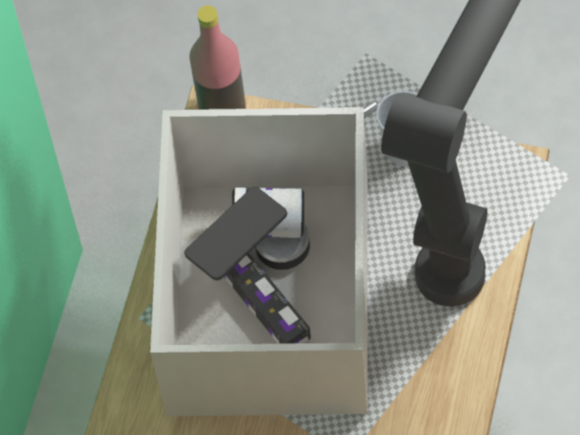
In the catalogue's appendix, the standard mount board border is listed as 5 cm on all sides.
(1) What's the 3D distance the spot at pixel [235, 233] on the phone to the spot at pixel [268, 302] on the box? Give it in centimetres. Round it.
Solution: around 12 cm
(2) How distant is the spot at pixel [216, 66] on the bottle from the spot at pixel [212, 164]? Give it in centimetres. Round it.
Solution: around 16 cm
